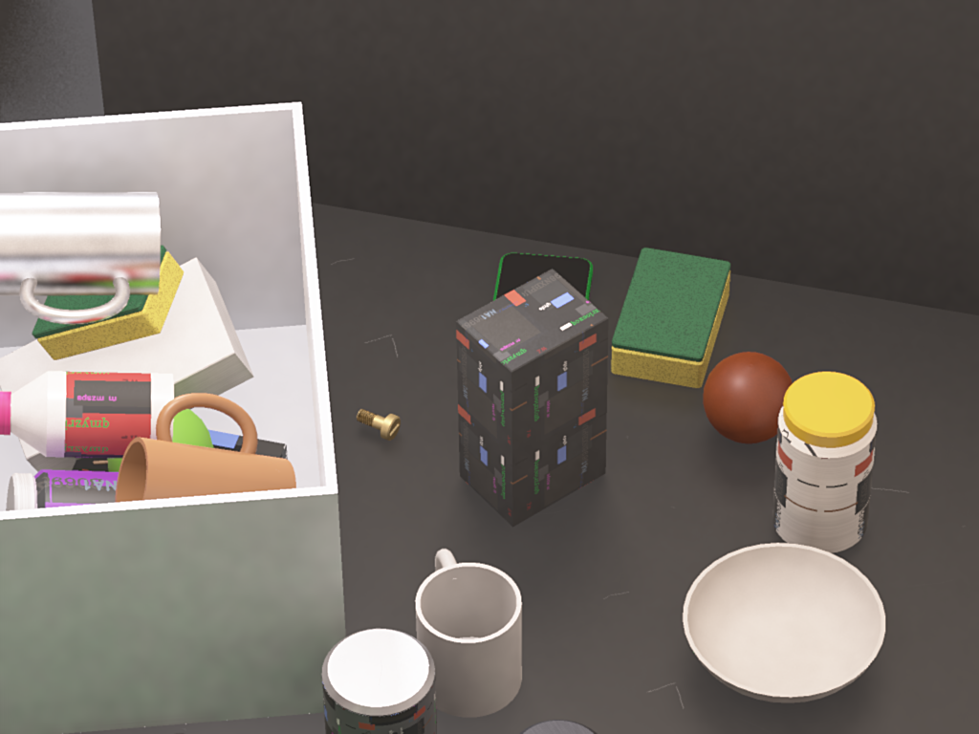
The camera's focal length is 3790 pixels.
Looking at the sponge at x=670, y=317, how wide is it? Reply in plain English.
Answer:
It's about 0.07 m across.
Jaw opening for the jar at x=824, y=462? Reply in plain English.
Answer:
My estimate is 0.07 m.
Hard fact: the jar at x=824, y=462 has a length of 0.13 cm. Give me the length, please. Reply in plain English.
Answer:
0.13 cm can't be right. It looks like about 0.13 m.
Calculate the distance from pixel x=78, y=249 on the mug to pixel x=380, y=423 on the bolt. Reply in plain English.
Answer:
They're about 0.28 m apart.
